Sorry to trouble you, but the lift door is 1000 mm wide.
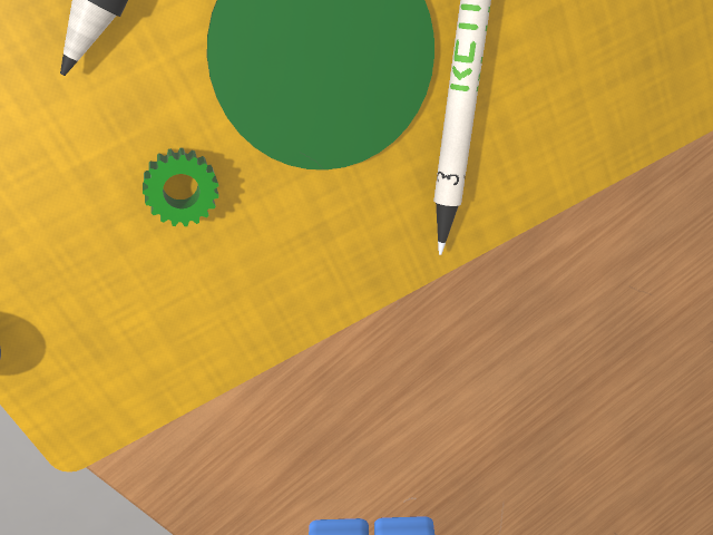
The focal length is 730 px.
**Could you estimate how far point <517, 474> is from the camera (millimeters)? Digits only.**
404

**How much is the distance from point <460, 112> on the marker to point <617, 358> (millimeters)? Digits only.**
175

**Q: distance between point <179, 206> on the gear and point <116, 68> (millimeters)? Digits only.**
57

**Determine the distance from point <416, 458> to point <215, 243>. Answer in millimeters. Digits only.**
160

